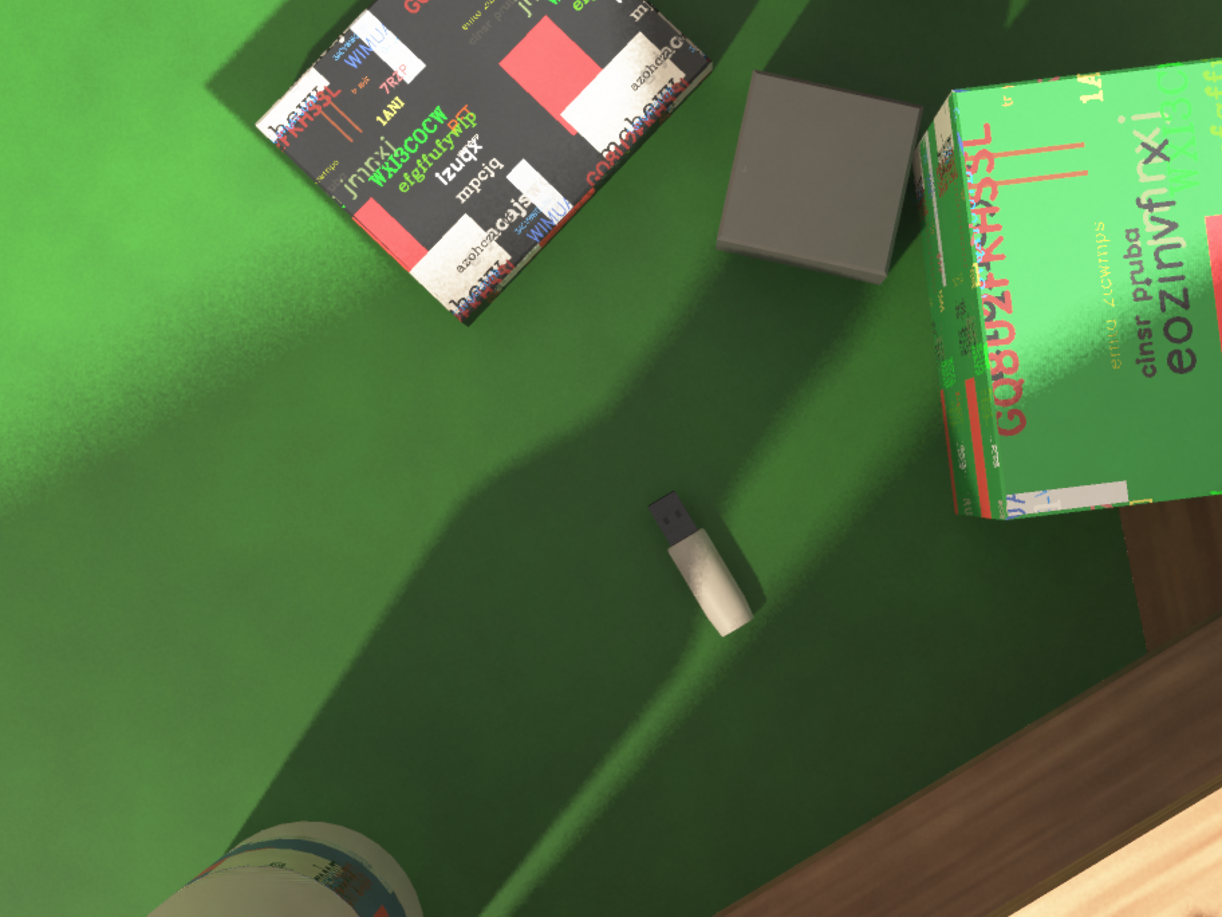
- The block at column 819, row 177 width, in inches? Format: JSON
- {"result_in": 1.7}
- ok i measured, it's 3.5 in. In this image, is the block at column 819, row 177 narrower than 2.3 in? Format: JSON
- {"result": false}
